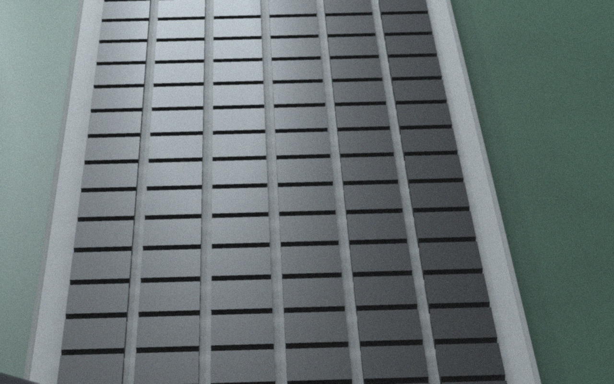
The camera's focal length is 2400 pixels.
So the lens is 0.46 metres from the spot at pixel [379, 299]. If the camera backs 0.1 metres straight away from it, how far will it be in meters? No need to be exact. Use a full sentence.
That comes to 0.56 metres.

